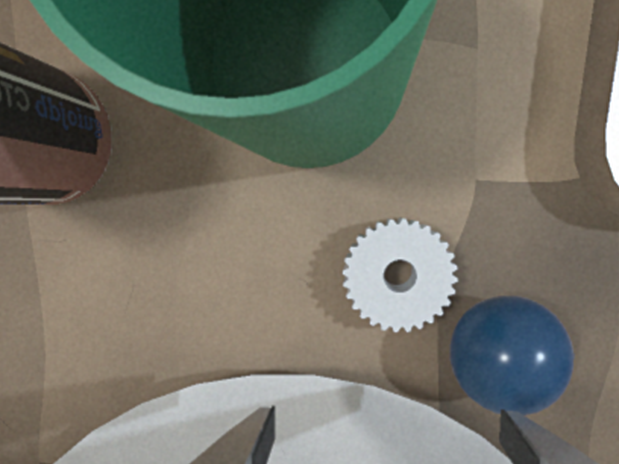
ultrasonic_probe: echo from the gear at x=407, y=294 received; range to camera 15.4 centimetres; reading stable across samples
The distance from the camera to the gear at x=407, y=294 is 15.4 centimetres.
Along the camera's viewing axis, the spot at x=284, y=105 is 7.3 centimetres out.
